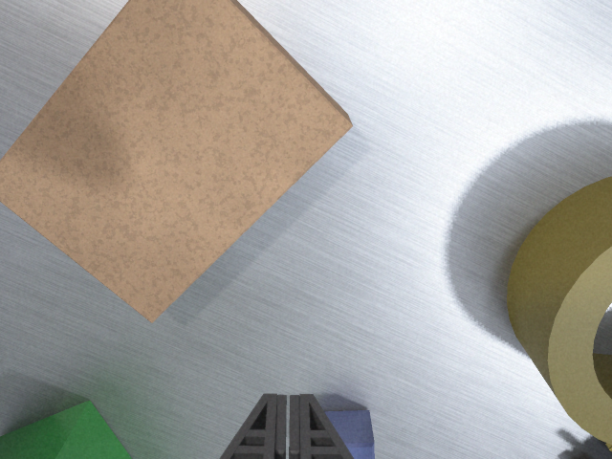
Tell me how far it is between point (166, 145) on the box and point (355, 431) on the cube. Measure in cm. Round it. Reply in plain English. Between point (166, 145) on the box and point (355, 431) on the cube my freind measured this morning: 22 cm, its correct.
The 3D distance between point (166, 145) on the box and point (355, 431) on the cube comes to 22 cm.
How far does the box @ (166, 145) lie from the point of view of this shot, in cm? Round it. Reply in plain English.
The camera sees the box @ (166, 145) at a depth of 28 cm.
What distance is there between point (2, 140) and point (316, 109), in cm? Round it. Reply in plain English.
In the real scene, point (2, 140) and point (316, 109) are separated by 19 cm, point to point.
